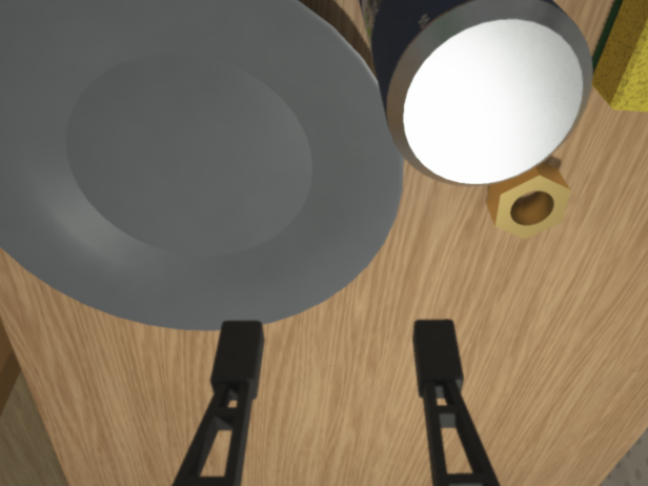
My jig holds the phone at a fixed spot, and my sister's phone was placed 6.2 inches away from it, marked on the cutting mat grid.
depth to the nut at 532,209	12.7 inches
